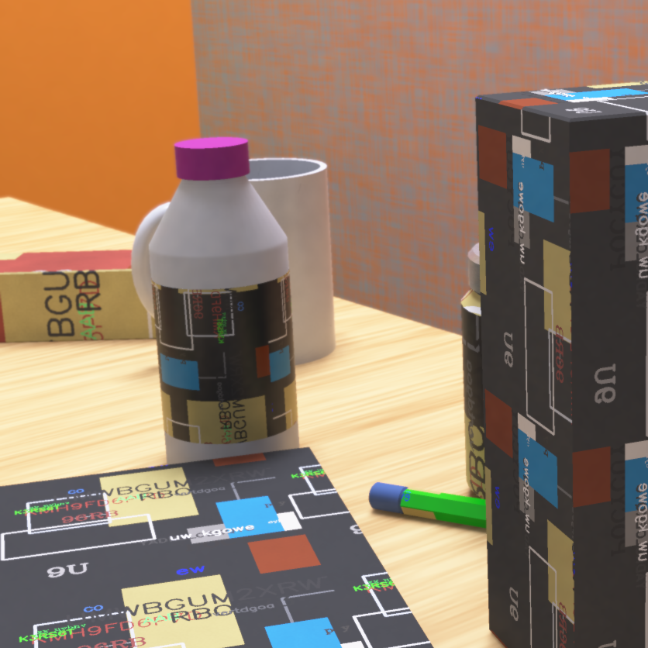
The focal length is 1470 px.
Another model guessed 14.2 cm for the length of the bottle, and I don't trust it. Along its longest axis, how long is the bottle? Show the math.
Distance ≈ 60.0 cm
Endpoints: (210, 138), (234, 456)
Span in pixels = sqrt((234 - 210)^2 + (456 - 138)^2) = 319 px
Physical span = distance * span in pixels / focal length = 60.0 * 319 / 1470 = 13.0 cm
